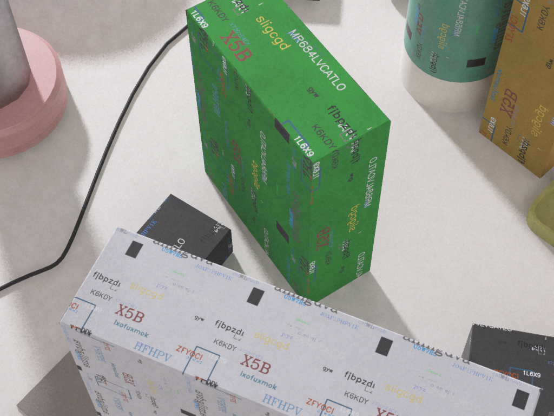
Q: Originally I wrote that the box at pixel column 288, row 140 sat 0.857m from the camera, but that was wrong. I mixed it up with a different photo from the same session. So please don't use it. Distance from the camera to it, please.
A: Approx. 0.629m.
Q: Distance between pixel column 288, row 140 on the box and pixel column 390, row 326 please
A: Approx. 0.204m.
